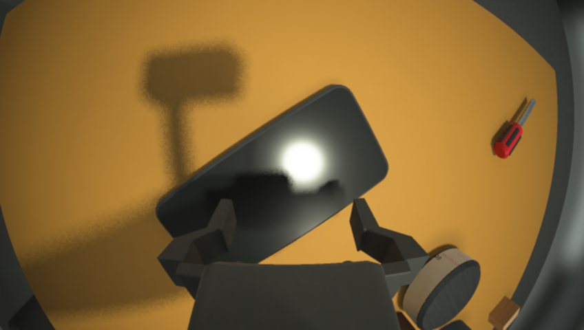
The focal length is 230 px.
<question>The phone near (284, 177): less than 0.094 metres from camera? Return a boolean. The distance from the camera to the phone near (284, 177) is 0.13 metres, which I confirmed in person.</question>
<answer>False.</answer>
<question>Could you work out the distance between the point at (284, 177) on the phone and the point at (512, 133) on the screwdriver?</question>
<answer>Straight line: 0.231 metres.</answer>
